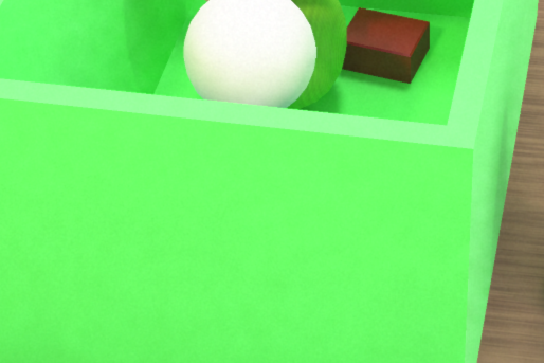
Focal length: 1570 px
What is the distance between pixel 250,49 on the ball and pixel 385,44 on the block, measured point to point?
Pixel 250,49 on the ball and pixel 385,44 on the block are 17.6 centimetres apart.
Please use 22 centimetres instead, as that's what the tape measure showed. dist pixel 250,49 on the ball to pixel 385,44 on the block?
In the real scene, pixel 250,49 on the ball and pixel 385,44 on the block are separated by 22 centimetres, point to point.
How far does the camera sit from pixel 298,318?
The distance between the lens and pixel 298,318 is 76.1 centimetres.
